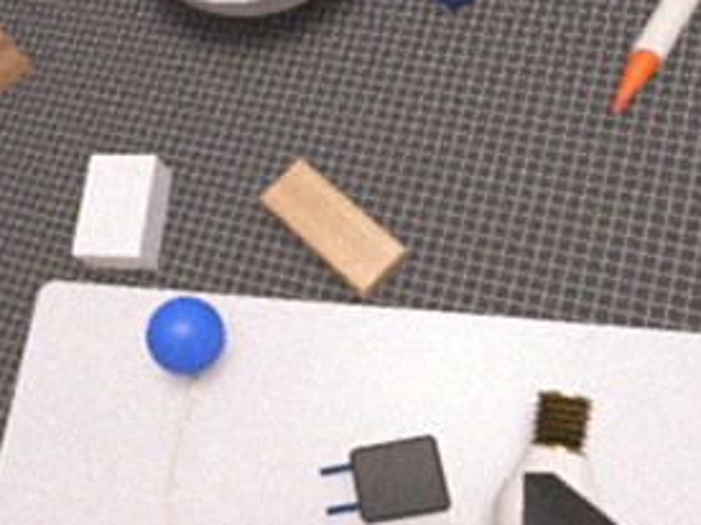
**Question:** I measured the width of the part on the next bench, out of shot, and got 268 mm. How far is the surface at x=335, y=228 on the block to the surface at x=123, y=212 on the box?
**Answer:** 123 mm

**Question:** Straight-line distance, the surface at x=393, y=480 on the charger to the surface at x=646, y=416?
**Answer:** 125 mm

